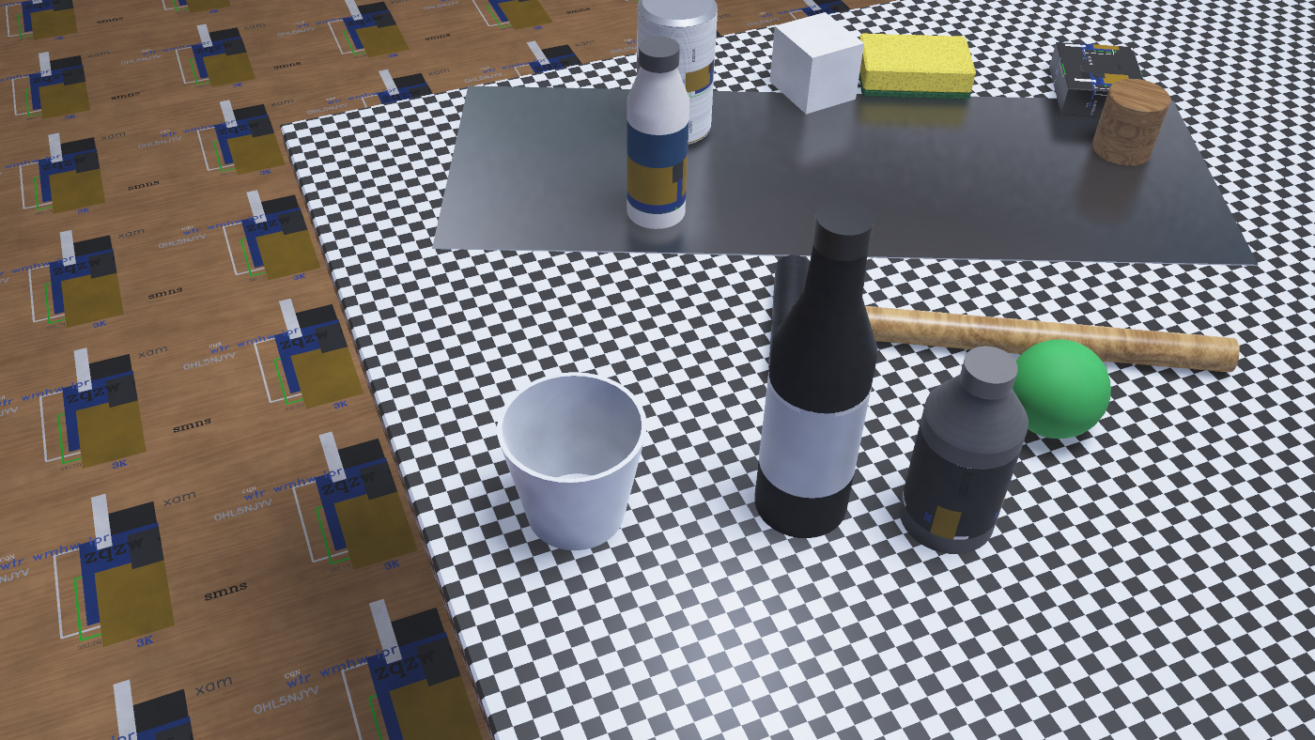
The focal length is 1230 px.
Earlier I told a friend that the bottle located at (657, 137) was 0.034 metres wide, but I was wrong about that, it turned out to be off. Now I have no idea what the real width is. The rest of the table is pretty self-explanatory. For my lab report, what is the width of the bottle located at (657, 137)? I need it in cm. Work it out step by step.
Depth ≈ 93.7 cm
Edge pixels: (626, 132), (688, 132)
Size in pixels = 688 - 626 = 62 px
Real size = depth × size in pixels / focal length = 93.7 × 62 / 1230 = 4.7 cm
